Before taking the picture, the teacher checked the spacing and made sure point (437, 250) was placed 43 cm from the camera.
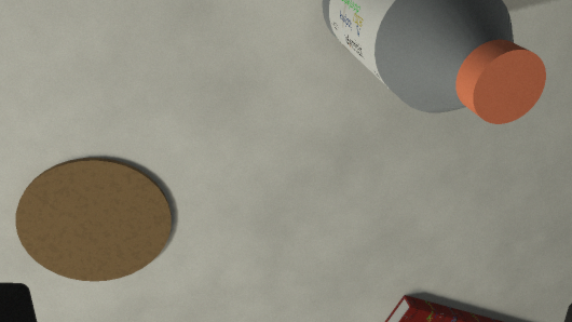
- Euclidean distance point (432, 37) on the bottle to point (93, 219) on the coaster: 25 cm
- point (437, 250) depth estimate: 43 cm
